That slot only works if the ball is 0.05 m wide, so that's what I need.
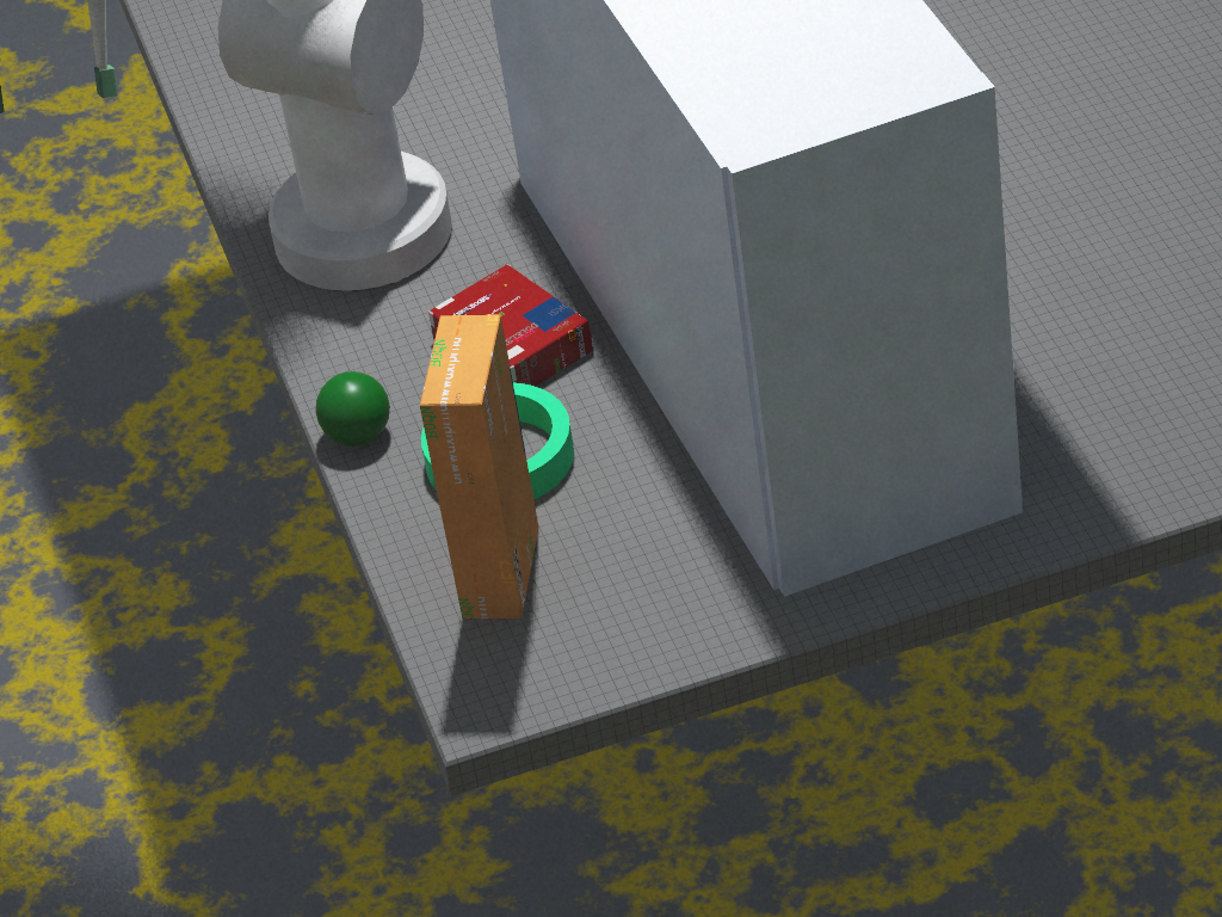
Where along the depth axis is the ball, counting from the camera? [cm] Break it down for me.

Physical size ≈ 4.8 cm
Edges: (326, 382), (378, 433)
Size in the image = √((378 − 326)² + (433 − 382)²) = 73 px
Focal length ≈ 3890 px
Distance = focal length × physical size ÷ size in the image = 3890 × 4.8 ÷ 73 = 255.8 cm
